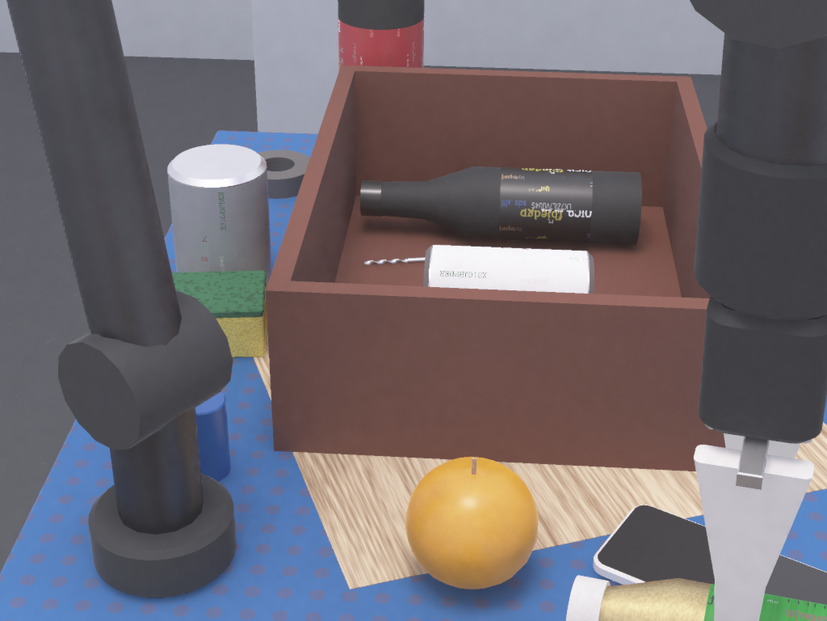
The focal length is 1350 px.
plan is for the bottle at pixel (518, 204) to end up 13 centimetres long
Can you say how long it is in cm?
about 23.1 cm
